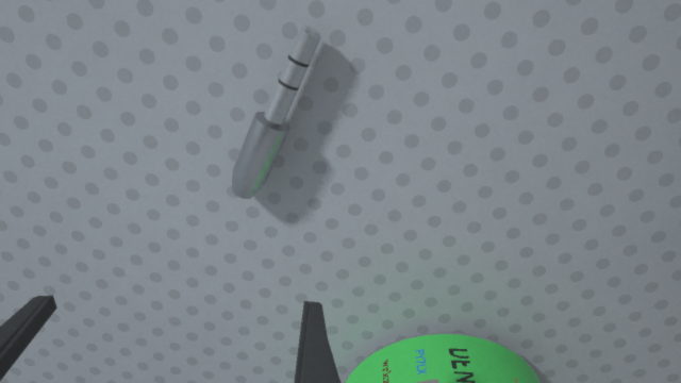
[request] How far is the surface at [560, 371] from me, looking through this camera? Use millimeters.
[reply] Around 201 mm
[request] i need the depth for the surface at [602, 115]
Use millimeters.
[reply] Around 150 mm
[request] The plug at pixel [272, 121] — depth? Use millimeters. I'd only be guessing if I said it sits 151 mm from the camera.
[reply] Around 146 mm
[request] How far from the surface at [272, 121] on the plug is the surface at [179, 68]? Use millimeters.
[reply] Around 33 mm
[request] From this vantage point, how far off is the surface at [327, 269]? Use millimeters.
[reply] Around 182 mm
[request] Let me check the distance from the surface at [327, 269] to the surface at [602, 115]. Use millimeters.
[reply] Around 105 mm
